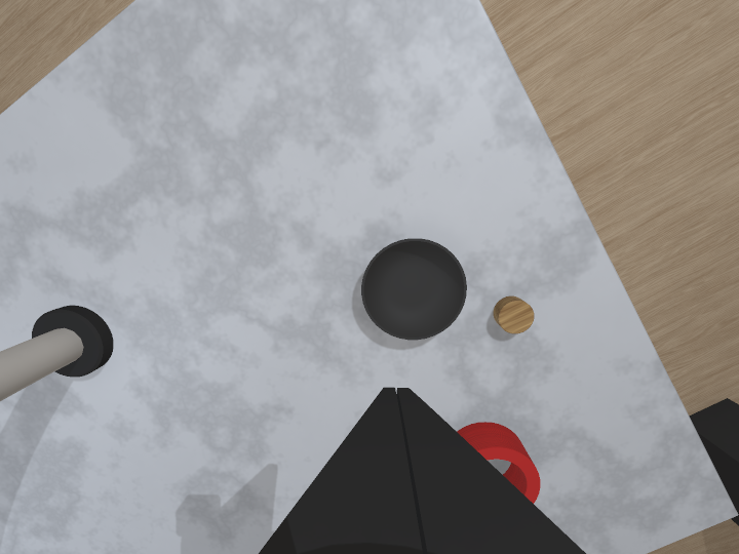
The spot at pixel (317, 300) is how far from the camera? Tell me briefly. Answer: Relative to the camera, the spot at pixel (317, 300) sits at a depth of 41.9 centimeters.
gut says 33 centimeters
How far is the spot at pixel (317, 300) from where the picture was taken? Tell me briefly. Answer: The depth of the spot at pixel (317, 300) is 41.9 centimeters.
